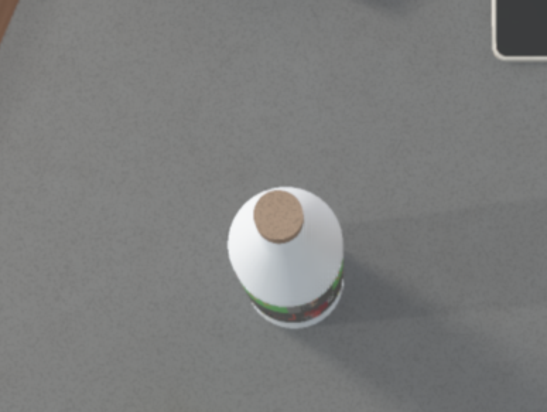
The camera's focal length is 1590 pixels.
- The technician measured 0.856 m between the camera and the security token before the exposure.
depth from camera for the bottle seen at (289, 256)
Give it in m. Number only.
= 1.004
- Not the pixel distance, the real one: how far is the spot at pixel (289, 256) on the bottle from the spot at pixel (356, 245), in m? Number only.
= 0.244
